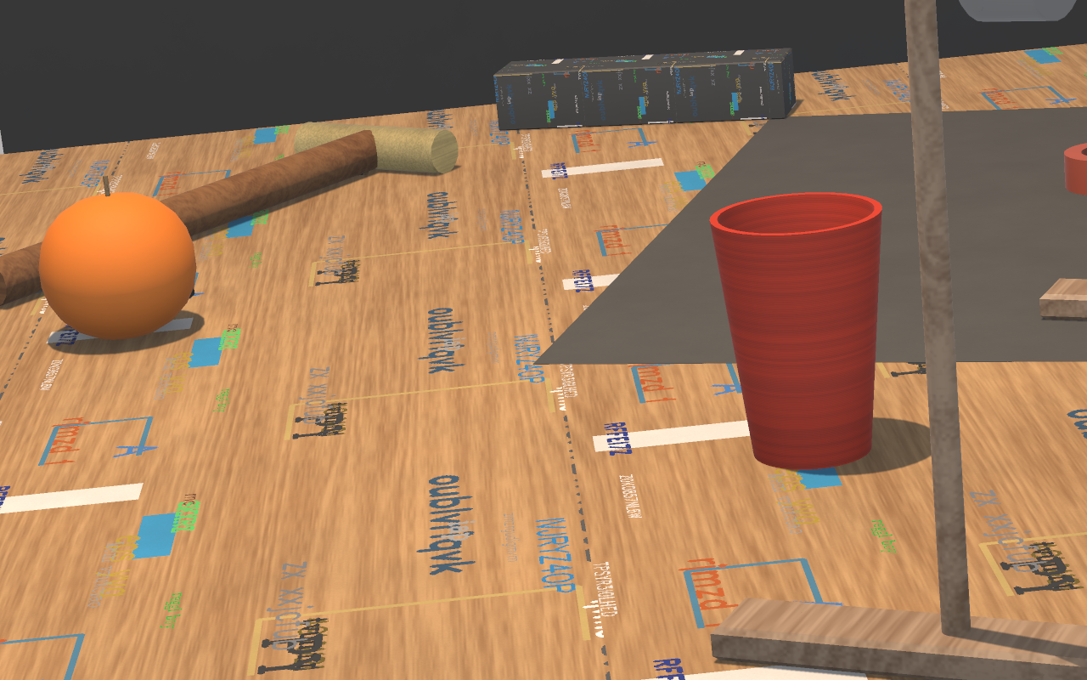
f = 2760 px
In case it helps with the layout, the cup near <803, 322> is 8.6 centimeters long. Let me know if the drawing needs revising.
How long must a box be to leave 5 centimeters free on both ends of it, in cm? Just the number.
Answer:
18.6
